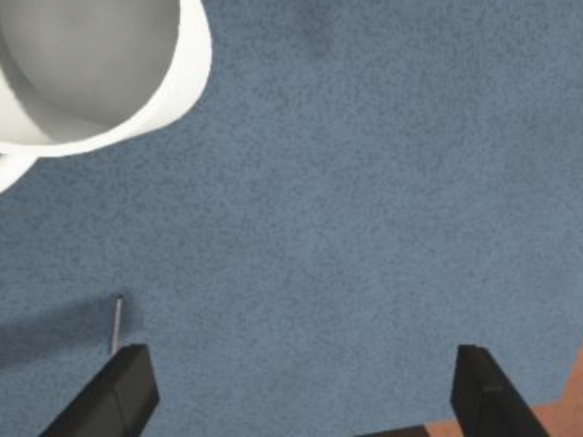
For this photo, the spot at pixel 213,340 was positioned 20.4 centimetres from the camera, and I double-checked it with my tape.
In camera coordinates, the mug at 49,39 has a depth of 14 centimetres.
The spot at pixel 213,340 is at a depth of 20.4 centimetres.
